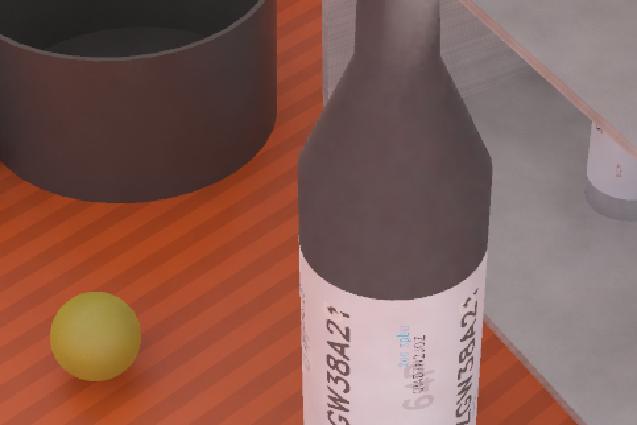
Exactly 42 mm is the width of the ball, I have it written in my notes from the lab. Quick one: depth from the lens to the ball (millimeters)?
839

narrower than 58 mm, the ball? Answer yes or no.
yes

